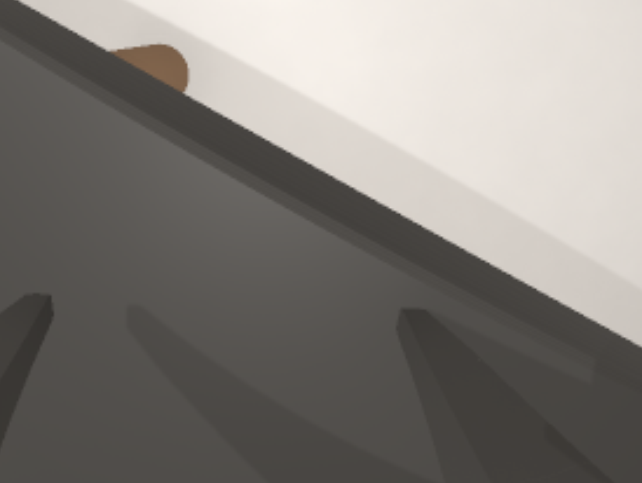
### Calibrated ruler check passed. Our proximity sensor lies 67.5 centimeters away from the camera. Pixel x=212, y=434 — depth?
13.4 centimeters

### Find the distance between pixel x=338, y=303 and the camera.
11.5 centimeters

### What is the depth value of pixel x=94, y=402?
13.5 centimeters

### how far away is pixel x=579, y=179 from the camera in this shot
74.6 centimeters

